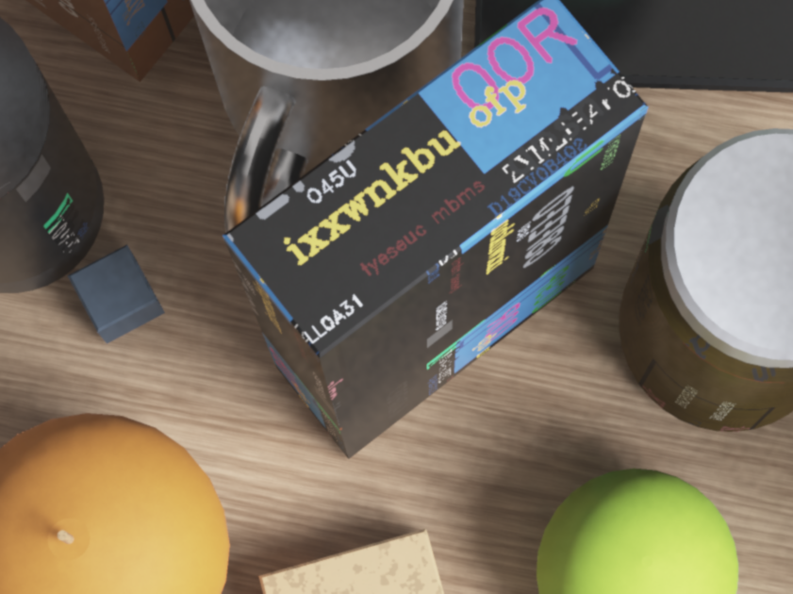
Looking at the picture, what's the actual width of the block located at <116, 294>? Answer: 19 mm
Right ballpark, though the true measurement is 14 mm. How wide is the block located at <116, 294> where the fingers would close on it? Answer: 14 mm
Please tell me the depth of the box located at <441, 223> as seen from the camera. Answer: 338 mm
